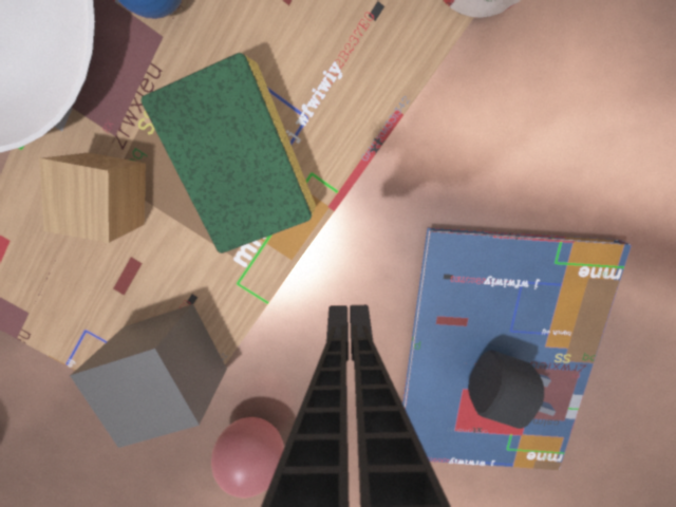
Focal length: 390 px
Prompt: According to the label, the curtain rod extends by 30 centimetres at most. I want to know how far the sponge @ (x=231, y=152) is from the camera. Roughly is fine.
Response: 22 centimetres

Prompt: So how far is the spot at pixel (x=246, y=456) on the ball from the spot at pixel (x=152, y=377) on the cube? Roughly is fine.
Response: 10 centimetres

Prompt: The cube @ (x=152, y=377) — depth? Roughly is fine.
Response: 24 centimetres

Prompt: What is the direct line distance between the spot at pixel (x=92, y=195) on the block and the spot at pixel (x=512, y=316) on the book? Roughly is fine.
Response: 29 centimetres

